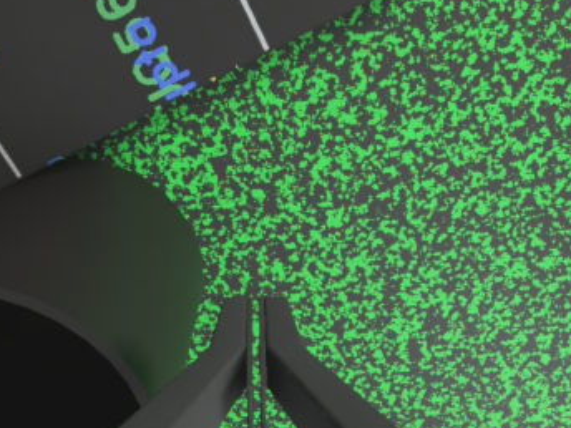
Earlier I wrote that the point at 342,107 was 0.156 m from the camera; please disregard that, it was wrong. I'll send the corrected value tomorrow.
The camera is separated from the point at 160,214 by 0.201 m.
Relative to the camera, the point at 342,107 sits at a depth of 0.206 m.
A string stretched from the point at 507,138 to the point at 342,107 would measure 0.058 m.
